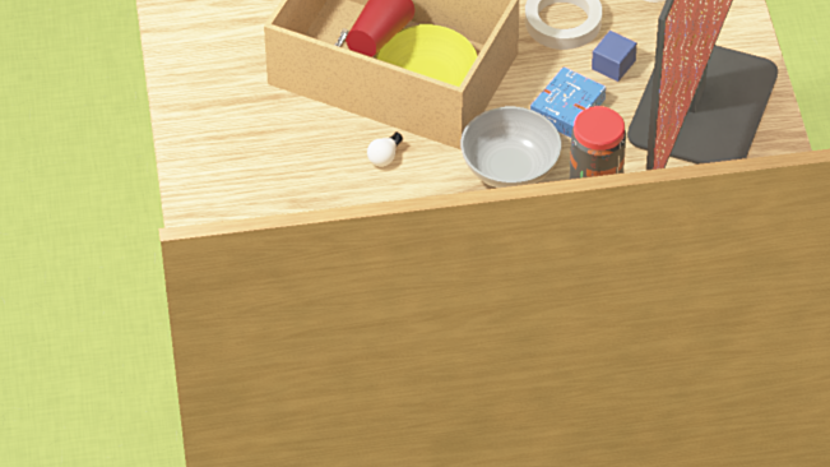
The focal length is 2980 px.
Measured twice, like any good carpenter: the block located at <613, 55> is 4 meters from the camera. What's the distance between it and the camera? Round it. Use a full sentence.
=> The range from the camera to the block located at <613, 55> is 4 meters.
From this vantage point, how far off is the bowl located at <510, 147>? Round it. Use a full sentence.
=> The range from the camera to the bowl located at <510, 147> is 3.9 meters.
